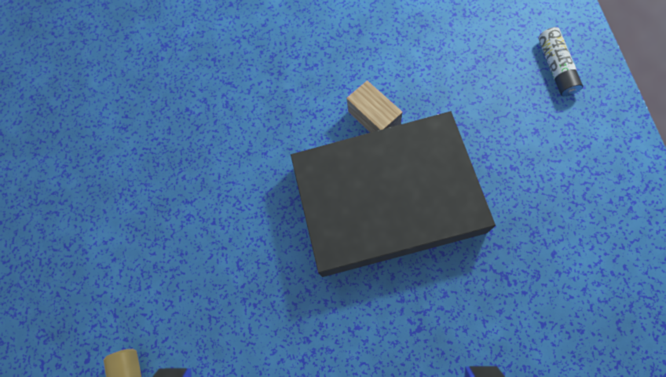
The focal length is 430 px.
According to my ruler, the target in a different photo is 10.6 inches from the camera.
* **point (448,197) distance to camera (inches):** 15
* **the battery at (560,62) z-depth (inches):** 16.8
